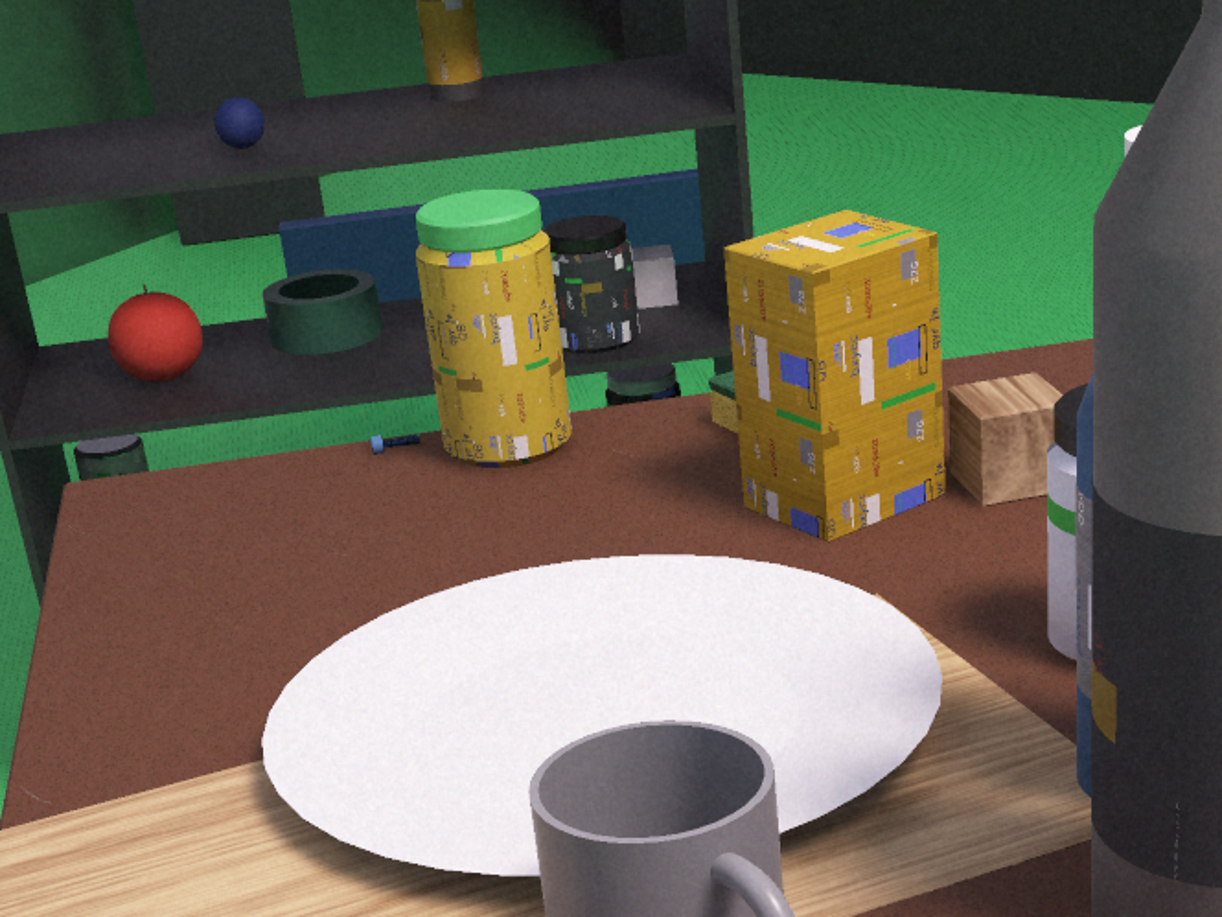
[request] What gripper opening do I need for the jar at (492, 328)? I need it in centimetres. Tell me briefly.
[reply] 6.4cm wide.
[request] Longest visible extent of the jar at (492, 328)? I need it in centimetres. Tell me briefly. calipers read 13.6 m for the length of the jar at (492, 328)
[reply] I think there's been a mix-up: it looks like 13.6cm, not 13.6 m.
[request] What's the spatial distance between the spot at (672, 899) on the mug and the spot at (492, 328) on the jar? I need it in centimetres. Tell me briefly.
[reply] It's about 50.7cm.
